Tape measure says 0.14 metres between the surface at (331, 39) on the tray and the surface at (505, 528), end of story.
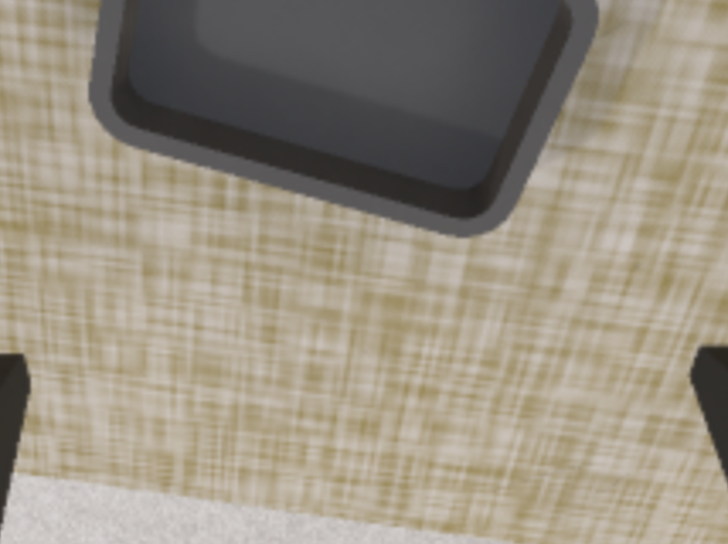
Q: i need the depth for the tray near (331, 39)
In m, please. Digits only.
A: 0.16
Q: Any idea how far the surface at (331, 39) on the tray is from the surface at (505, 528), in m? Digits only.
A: 0.14
